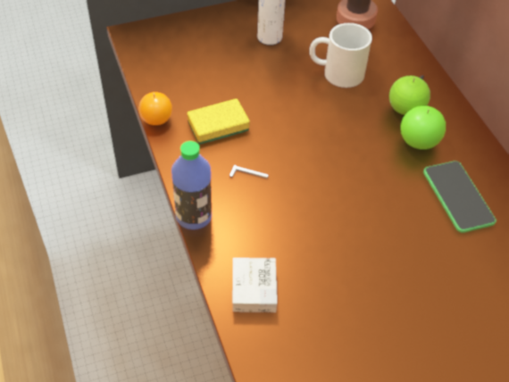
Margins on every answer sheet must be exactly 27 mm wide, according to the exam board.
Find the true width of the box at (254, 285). 68 mm.
